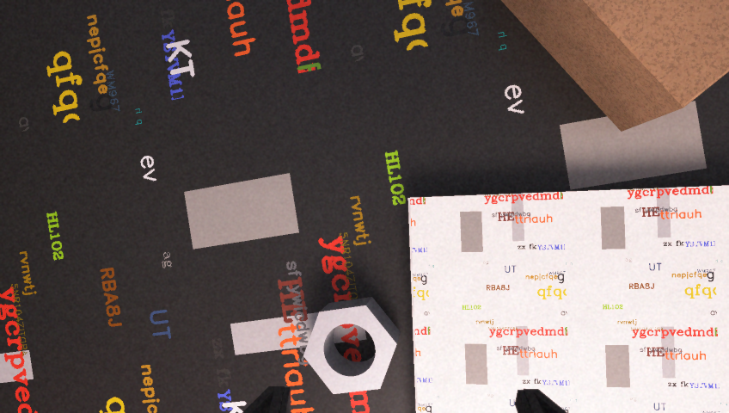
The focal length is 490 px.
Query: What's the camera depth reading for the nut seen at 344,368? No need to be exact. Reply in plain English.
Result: Depth: 24 centimeters.
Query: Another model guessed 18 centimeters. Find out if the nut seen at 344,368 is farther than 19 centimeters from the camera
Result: yes
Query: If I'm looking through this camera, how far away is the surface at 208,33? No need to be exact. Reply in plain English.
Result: I'd estimate 26 centimeters.
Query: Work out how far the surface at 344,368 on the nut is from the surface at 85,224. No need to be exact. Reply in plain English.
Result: Around 16 centimeters, point to point.
